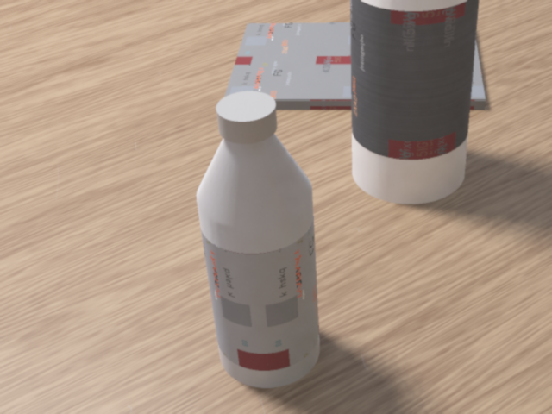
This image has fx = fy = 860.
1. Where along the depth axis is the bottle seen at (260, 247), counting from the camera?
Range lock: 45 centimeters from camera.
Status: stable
45 centimeters.
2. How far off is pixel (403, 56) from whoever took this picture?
About 57.8 centimeters.
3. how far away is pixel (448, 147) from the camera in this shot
About 62.9 centimeters.
